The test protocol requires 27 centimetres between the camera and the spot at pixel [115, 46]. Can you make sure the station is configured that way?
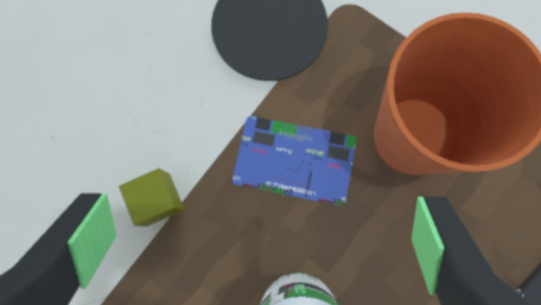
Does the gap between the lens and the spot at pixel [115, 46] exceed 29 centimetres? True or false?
true
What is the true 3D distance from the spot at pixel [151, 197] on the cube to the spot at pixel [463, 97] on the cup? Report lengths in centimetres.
22.4 centimetres
